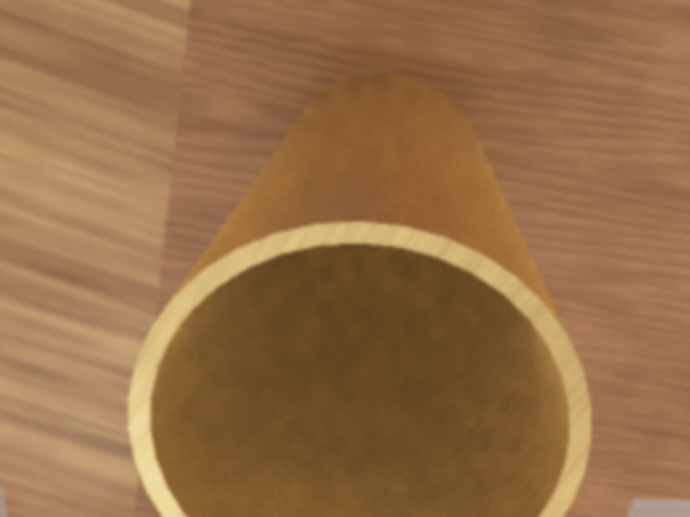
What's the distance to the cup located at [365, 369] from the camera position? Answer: ~212mm
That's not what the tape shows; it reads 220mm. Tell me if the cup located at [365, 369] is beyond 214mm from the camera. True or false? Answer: true
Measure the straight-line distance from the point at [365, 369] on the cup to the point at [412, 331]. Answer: ~15mm
